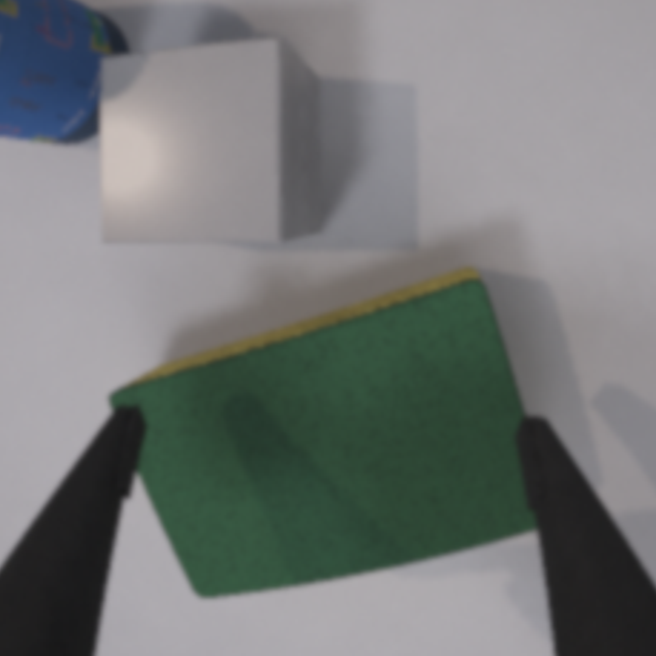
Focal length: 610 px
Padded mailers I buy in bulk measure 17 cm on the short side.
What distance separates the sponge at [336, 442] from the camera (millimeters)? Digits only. 162
